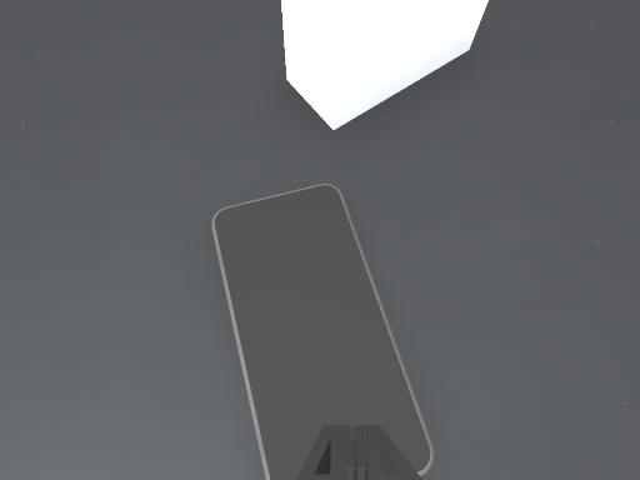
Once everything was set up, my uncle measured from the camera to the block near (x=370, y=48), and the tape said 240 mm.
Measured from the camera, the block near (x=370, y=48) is 240 mm away.
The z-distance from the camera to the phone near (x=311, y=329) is 223 mm.
